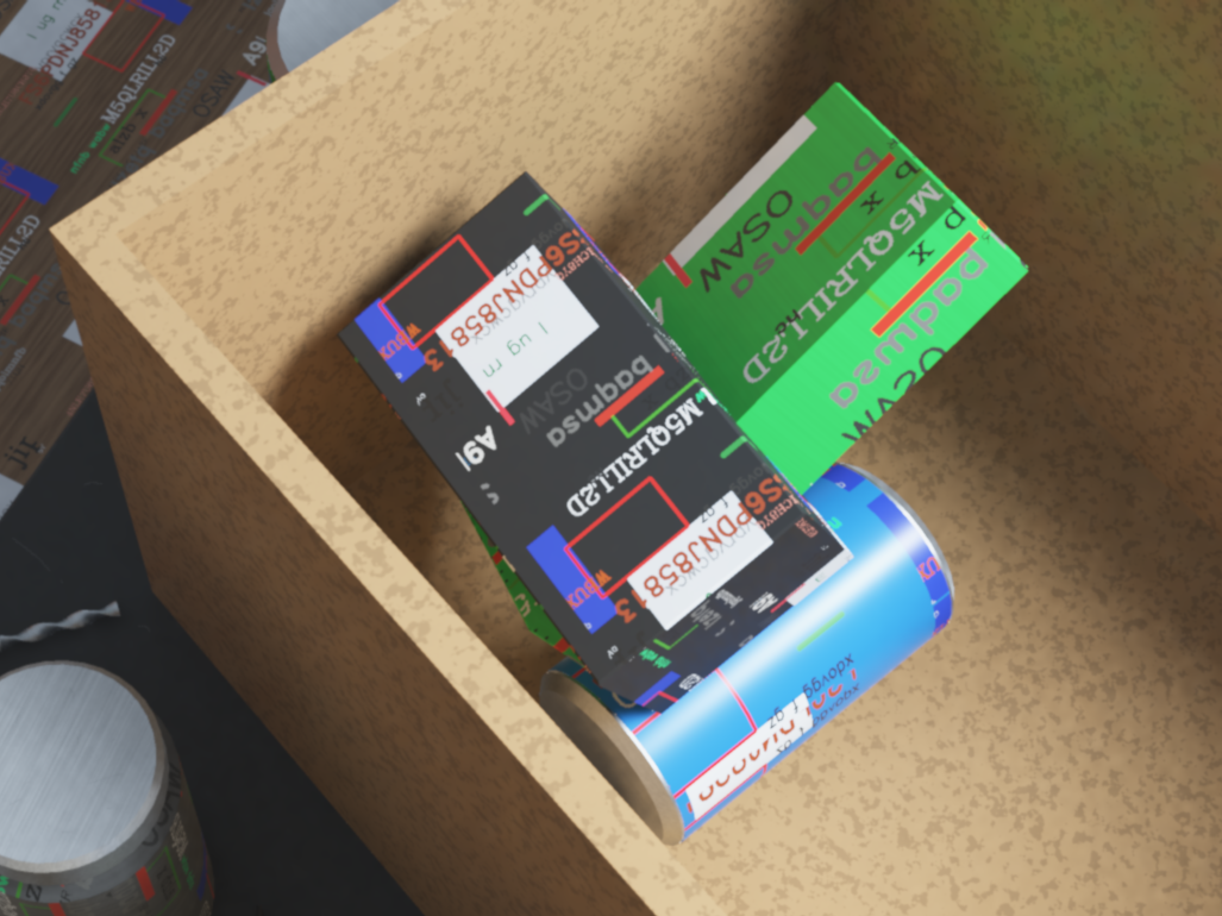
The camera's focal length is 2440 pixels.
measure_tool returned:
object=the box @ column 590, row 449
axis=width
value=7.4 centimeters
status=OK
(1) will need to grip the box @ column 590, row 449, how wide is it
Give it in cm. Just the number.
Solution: 7.4
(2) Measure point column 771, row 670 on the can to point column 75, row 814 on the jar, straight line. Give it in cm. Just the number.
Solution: 21.4
